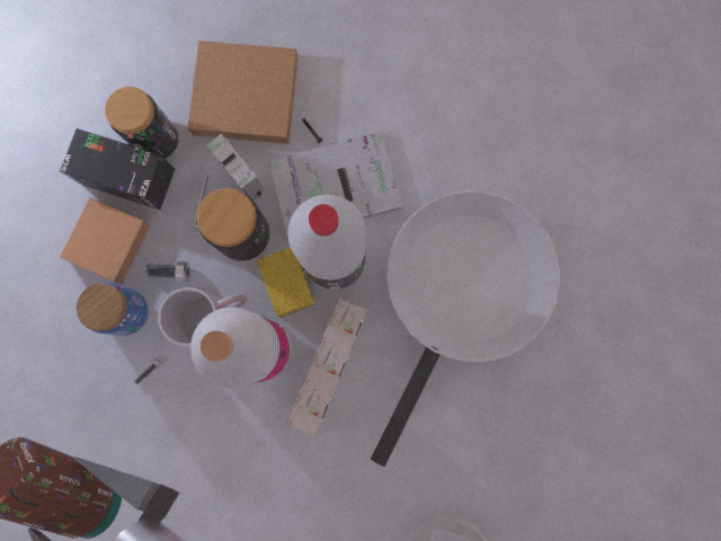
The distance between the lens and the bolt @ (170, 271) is 967 millimeters.
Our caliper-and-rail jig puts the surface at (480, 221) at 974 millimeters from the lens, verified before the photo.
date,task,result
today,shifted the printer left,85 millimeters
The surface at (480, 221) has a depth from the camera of 974 millimeters.
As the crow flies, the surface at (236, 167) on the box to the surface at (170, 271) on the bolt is 175 millimeters.
